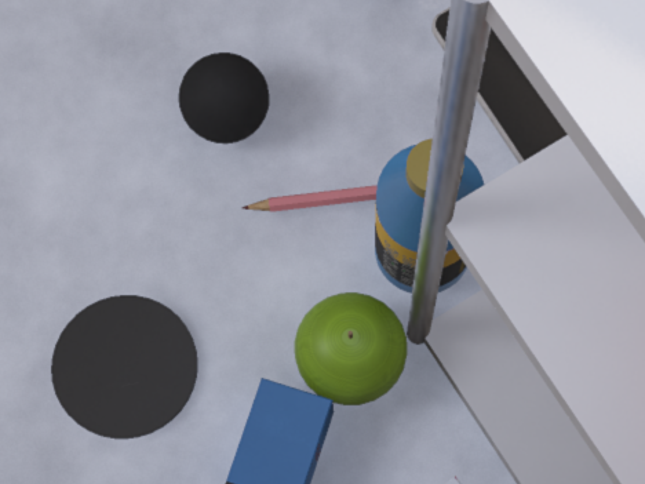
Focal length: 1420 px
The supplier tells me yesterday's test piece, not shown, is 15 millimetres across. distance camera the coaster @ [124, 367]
~871 millimetres
